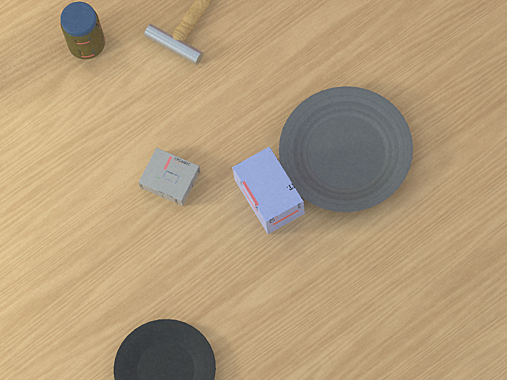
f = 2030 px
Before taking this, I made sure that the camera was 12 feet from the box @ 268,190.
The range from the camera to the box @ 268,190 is 12 feet.
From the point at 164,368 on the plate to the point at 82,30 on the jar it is 2 feet.
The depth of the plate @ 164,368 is 12 feet.
